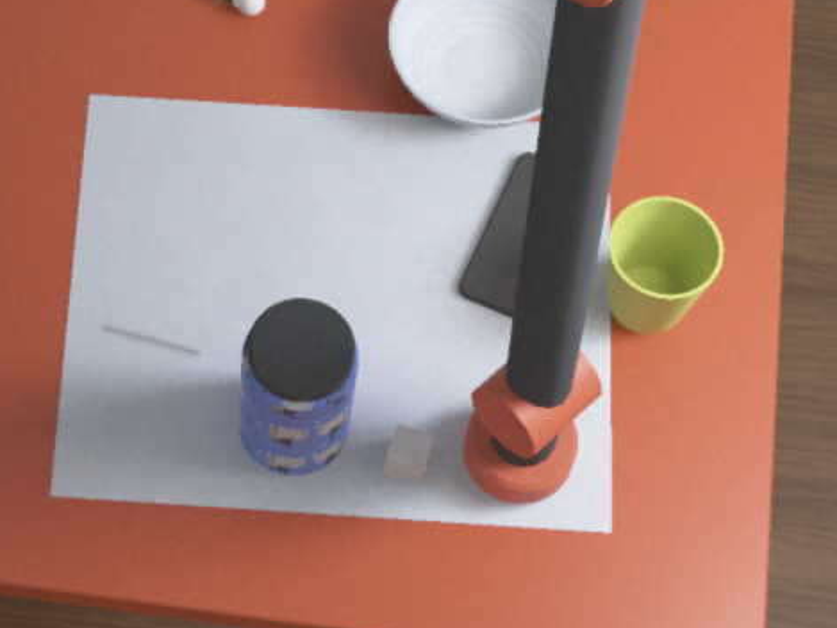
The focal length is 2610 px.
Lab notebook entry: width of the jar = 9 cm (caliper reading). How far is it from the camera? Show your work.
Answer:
Physical size ≈ 9.0 cm, as given
Endpoints: (242, 378), (351, 394)
Size in pixels = sqrt((351 - 242)^2 + (394 - 378)^2) = 110 px
Depth = focal length * physical size / size in pixels = 2610 * 9.0 / 110 = 213.5 cm
